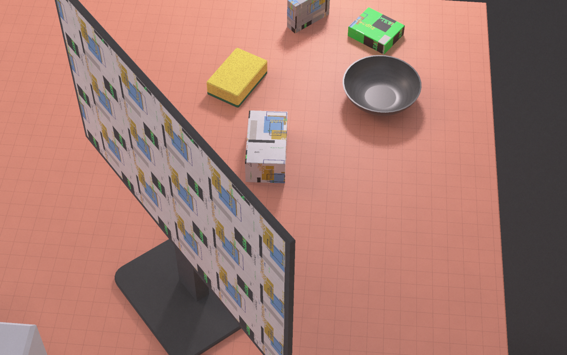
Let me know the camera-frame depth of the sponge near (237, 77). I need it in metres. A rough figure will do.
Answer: The camera is 2 meters from the sponge near (237, 77).
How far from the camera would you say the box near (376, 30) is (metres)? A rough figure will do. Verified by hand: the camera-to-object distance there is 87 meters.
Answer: Roughly 2.1 meters. The 87 meters figure must have the wrong number or unit.
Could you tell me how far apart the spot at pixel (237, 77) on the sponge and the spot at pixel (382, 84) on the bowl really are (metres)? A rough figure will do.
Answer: approx 0.3 meters
